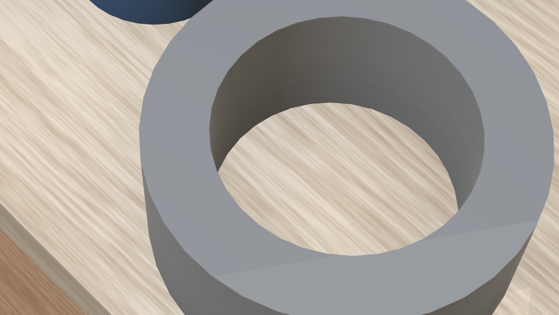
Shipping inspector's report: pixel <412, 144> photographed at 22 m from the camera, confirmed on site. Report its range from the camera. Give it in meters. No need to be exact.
I think there's been a mix-up: it looks like 0.43 m, not 22 m.
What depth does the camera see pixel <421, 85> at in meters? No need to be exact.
0.41 m
